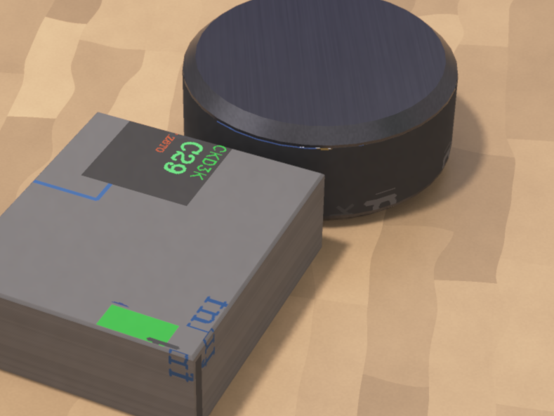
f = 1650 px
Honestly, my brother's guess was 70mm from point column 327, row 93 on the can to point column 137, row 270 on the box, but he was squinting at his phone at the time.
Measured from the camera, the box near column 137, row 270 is 438mm away.
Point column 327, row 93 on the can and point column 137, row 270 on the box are 91mm apart.
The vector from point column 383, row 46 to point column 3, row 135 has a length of 126mm.
